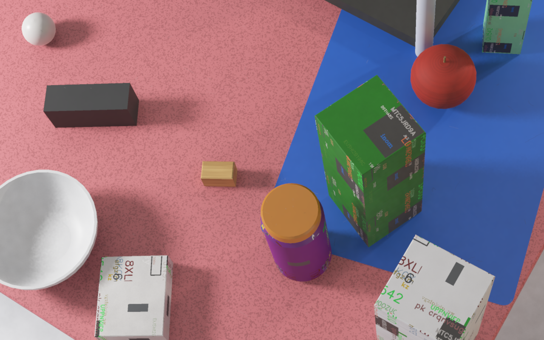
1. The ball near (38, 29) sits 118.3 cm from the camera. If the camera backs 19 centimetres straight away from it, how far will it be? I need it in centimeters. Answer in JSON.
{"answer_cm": 137.3}
